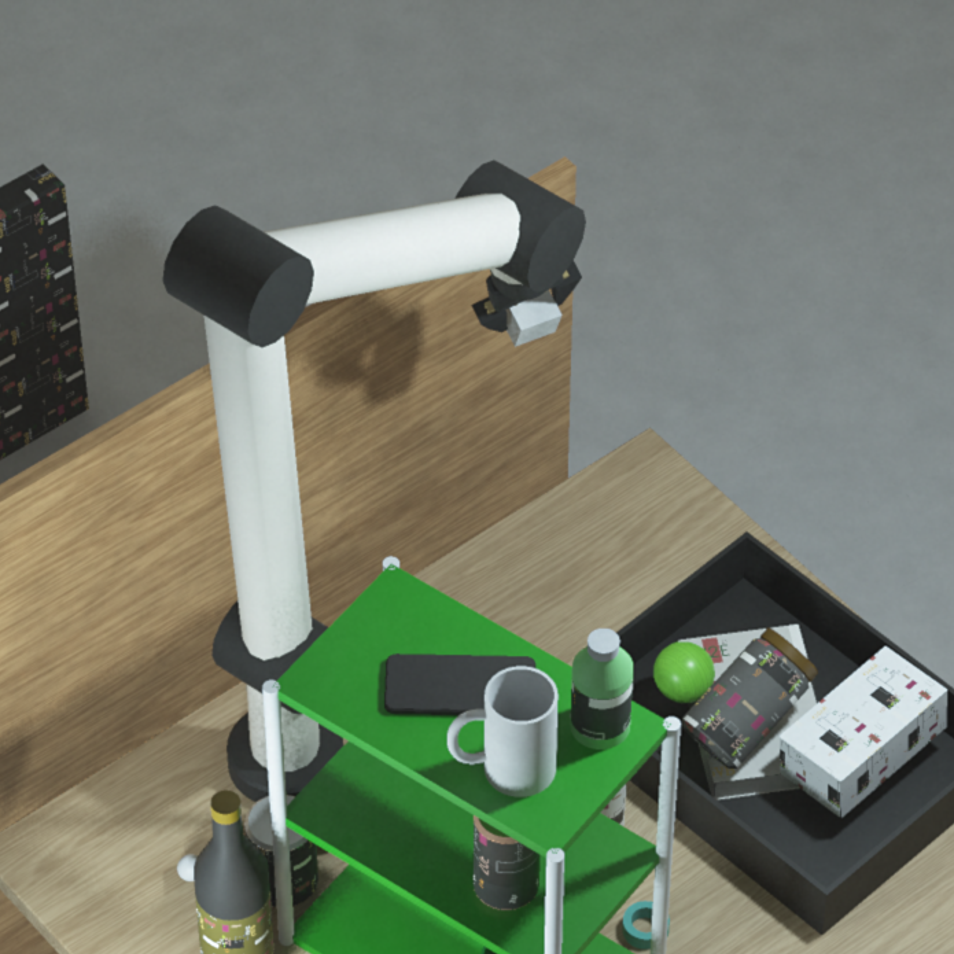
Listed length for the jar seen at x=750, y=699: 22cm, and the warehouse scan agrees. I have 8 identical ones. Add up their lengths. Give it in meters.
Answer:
1.76
